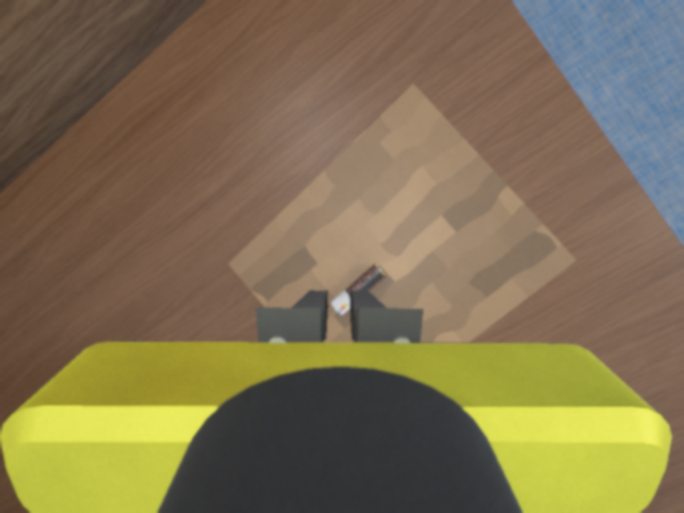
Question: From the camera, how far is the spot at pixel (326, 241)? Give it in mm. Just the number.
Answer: 443

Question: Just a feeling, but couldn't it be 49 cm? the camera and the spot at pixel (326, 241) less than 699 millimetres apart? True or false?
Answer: True

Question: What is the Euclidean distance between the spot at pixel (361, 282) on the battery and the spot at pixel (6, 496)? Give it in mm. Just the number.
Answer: 680

